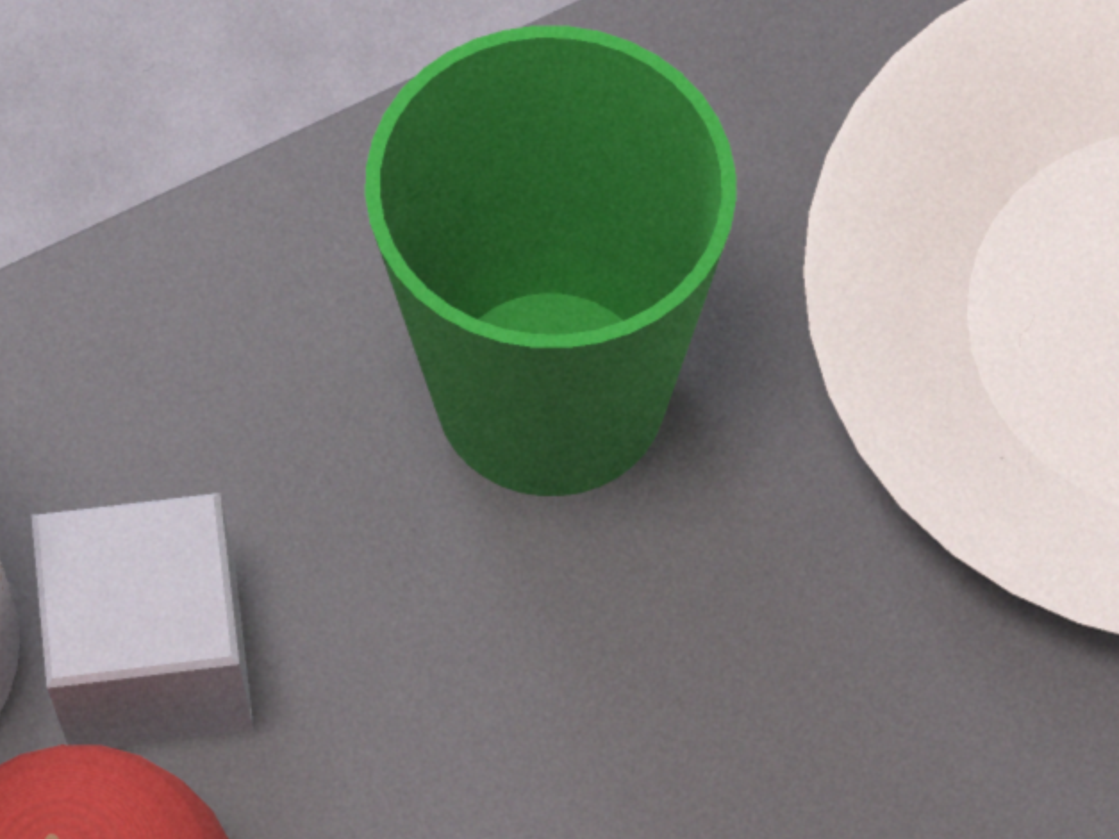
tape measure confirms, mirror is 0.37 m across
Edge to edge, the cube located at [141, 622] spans 0.041 m.
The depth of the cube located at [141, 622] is 0.708 m.
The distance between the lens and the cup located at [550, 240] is 0.764 m.
